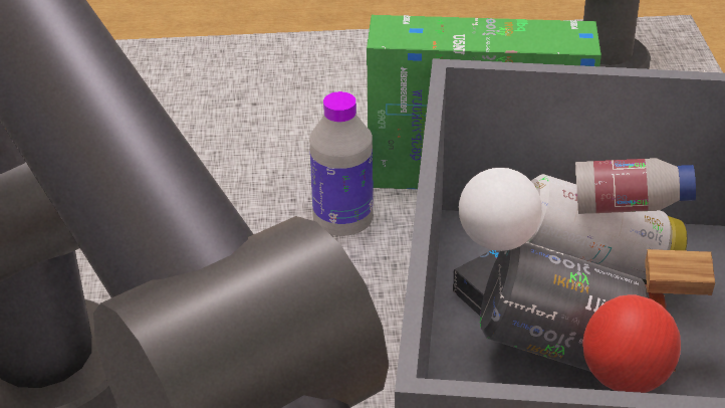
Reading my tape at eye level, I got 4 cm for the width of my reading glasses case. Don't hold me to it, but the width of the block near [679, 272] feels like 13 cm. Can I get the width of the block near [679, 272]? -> Roughly 3.5 cm.
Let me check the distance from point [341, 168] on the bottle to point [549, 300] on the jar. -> About 25.5 cm apart.
